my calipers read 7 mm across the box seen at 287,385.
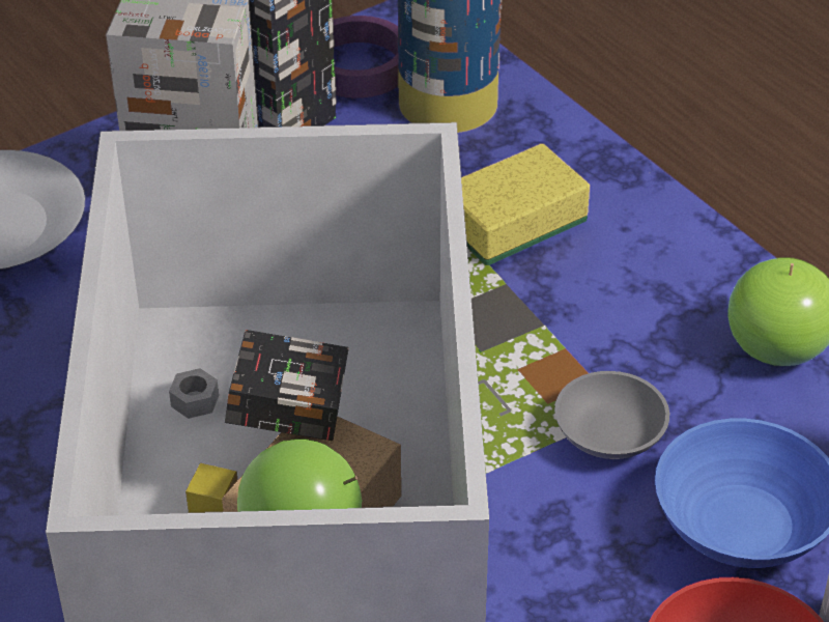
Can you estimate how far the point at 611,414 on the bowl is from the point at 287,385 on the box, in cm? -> ~26 cm
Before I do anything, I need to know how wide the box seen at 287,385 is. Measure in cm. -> About 7 cm, going by the photo. Is 7 mm a typo?
